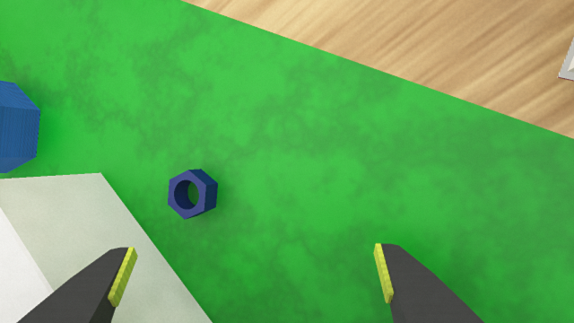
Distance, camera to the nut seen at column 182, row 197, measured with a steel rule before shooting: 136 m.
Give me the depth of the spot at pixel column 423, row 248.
Around 110mm.

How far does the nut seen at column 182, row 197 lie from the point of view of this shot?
136 m can't be right. It looks like about 136mm.

